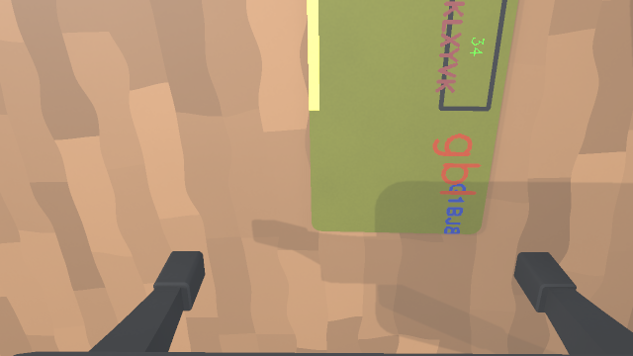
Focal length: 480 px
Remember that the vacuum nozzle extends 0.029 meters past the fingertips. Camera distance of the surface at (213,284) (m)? 0.171 meters.
